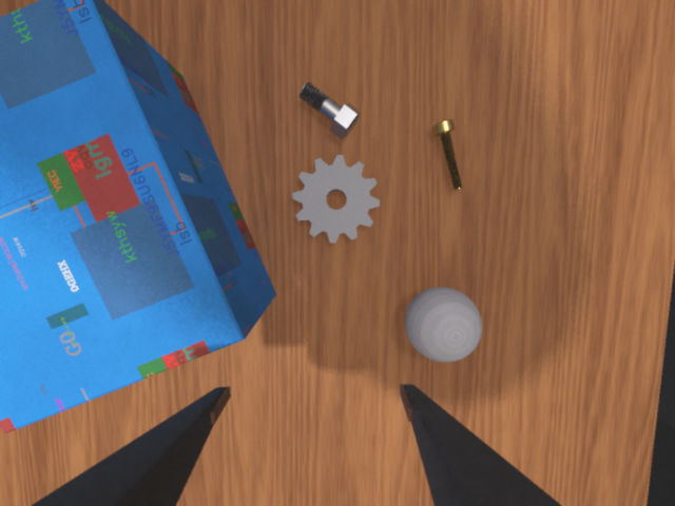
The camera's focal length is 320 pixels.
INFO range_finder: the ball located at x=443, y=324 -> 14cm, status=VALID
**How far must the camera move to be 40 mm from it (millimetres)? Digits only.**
100

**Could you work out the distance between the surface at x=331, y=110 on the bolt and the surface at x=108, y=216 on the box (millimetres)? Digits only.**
102

